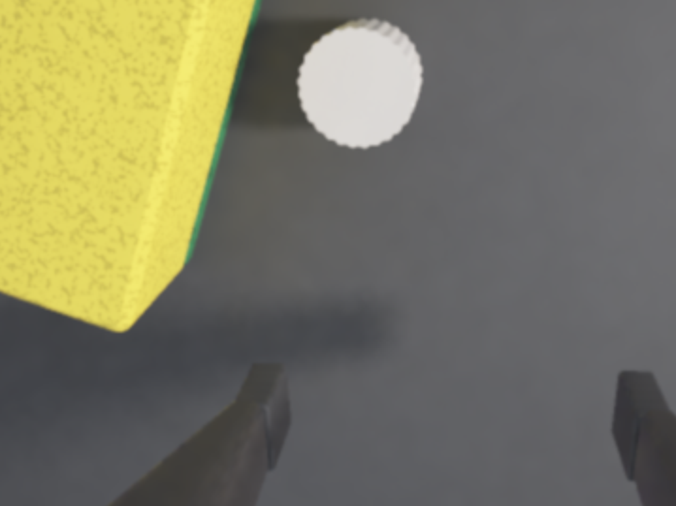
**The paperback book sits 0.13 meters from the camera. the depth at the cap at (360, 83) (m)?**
0.148

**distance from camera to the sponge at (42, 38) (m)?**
0.135

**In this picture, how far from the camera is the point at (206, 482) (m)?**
0.11

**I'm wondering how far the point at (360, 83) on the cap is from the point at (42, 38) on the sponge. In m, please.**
0.057

